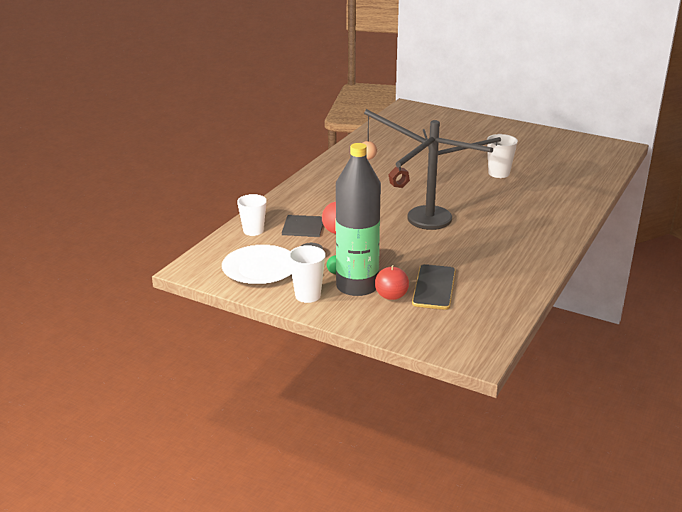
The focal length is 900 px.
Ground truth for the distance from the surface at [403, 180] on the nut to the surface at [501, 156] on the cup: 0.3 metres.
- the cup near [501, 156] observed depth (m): 2.1
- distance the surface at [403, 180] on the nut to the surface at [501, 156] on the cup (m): 0.3
